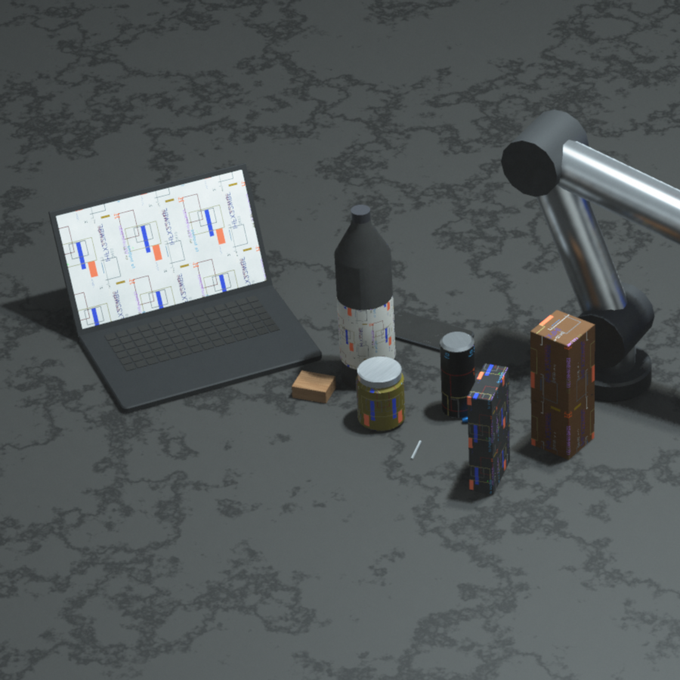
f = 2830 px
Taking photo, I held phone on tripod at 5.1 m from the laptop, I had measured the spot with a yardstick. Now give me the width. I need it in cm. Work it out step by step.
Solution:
Depth = 510.0 cm (given)
Endpoints: (73, 316), (267, 263)
Size in pixels = √((267 − 73)² + (316 − 263)²) = 201 px
Real size = depth × size in pixels ÷ focal length = 510.0 × 201 ÷ 2830 = 36.2 cm
